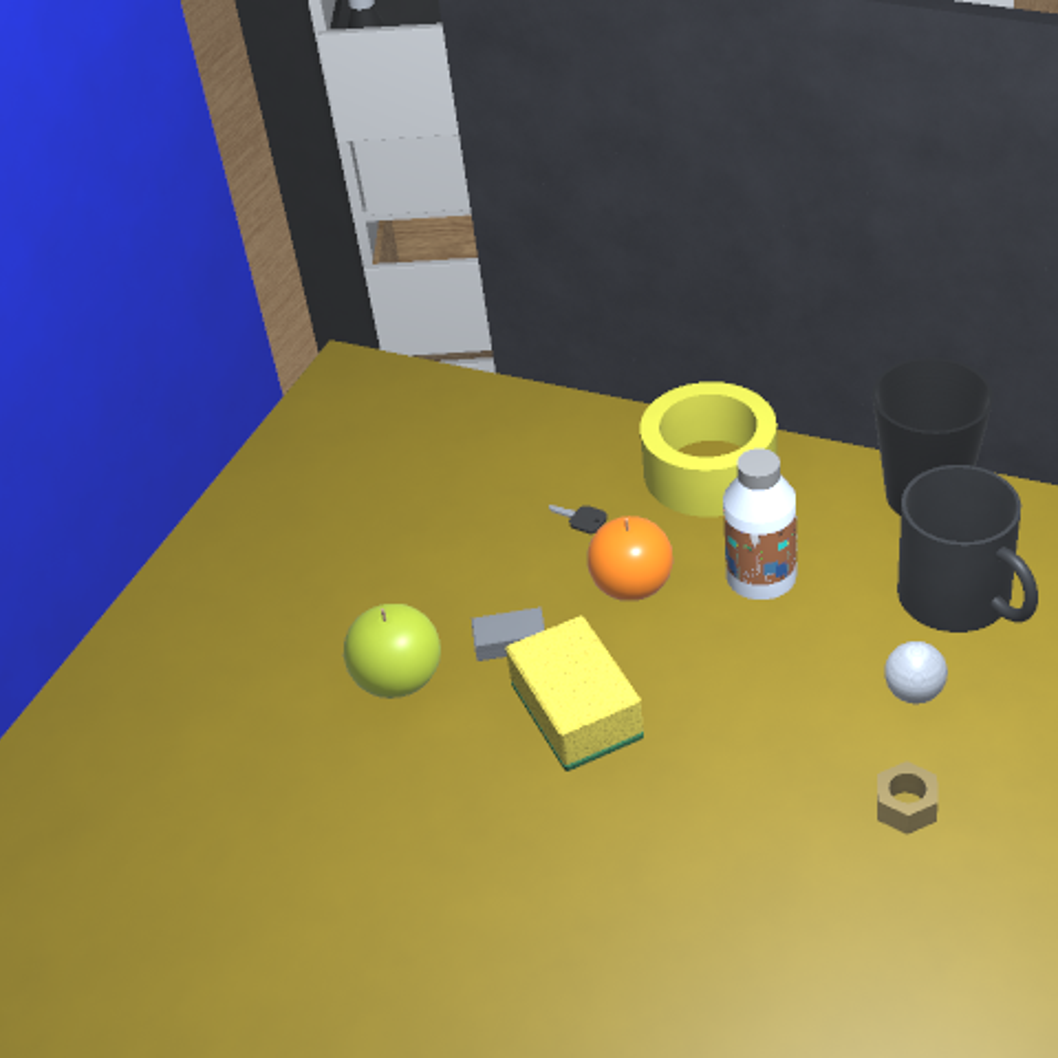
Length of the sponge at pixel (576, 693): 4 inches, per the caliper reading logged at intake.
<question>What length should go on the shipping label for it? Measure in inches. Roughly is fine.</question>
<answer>4 inches end to end.</answer>
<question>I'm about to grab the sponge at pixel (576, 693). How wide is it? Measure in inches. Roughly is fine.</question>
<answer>3 inches</answer>
